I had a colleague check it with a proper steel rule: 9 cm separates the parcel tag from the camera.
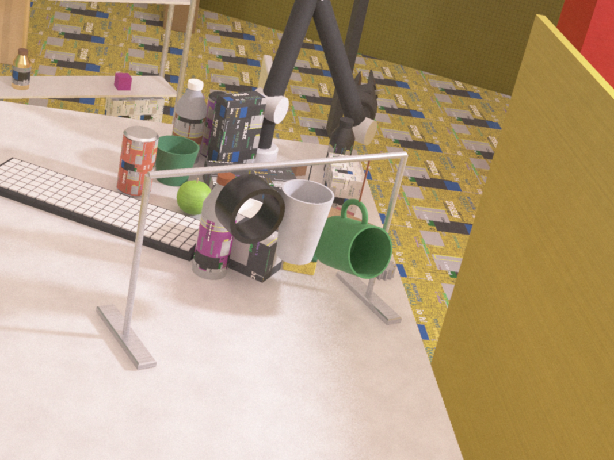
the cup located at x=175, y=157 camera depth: 212 cm
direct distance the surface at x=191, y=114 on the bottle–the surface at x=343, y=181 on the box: 33 cm
